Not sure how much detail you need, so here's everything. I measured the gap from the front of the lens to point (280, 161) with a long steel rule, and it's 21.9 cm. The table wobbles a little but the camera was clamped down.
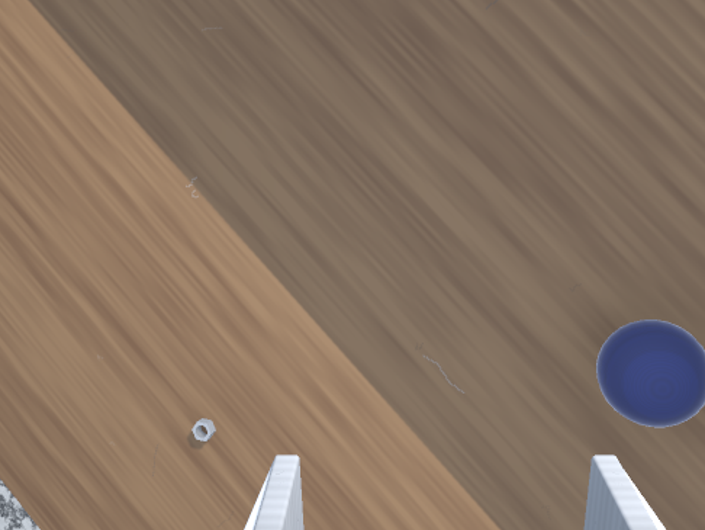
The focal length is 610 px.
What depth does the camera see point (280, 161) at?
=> 21.9 cm
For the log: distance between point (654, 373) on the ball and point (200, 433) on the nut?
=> Around 16.6 cm
